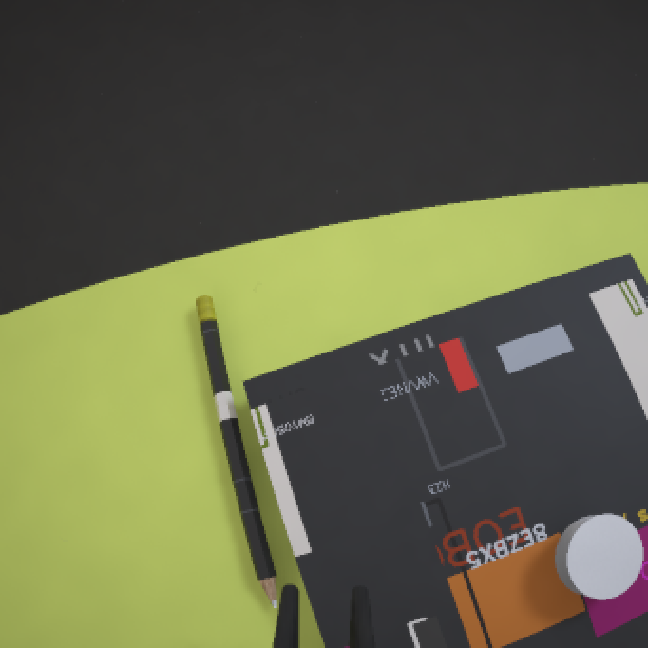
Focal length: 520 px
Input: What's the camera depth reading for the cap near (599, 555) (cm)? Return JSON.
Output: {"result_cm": 12.8}
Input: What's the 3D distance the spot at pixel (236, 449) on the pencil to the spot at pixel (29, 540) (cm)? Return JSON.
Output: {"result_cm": 10.3}
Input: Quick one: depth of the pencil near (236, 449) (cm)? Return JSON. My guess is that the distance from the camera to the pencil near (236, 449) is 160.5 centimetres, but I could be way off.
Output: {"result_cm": 17.5}
